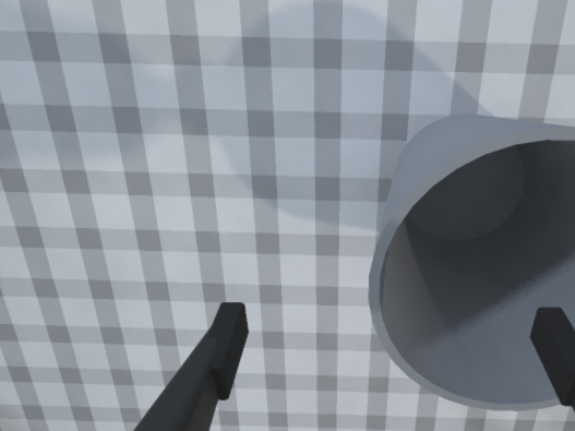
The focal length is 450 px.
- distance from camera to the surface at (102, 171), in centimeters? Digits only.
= 22.2
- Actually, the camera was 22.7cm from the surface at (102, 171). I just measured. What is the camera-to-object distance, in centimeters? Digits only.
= 22.7
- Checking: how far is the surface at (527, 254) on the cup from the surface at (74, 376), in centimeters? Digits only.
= 26.2
